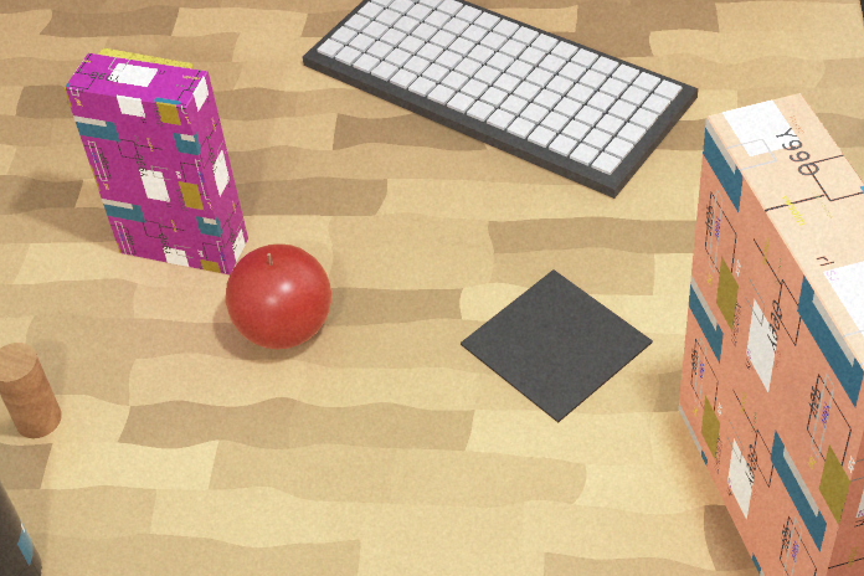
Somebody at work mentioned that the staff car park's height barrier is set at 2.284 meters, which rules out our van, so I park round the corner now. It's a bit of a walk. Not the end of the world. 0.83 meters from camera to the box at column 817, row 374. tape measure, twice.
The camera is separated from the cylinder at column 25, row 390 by 1.138 meters.
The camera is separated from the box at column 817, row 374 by 0.83 meters.
